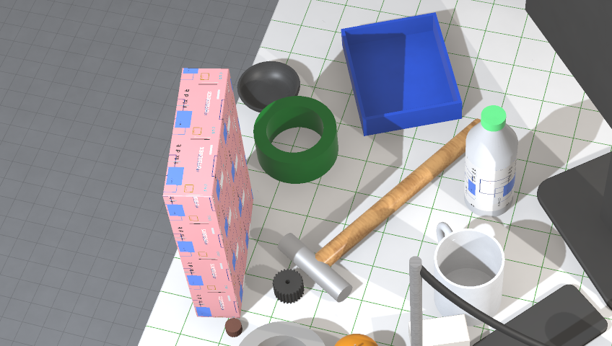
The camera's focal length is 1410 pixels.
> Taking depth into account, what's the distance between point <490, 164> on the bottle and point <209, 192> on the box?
0.38 meters
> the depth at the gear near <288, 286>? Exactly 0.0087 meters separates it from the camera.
I think there's been a mix-up: it looks like 1.76 meters, not 0.0087 meters.
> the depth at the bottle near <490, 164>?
1.72 meters
